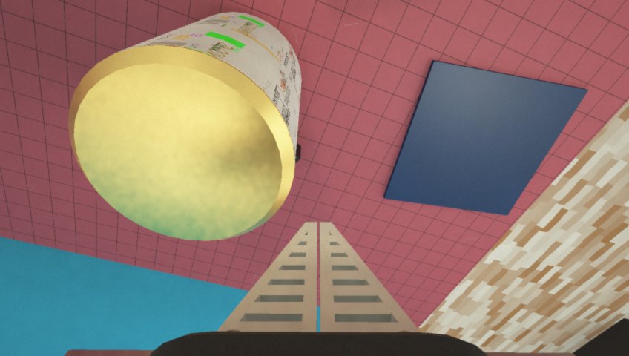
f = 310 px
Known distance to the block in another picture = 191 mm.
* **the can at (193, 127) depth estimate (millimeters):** 96
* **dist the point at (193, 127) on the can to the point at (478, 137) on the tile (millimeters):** 193
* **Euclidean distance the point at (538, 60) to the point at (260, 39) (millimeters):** 171
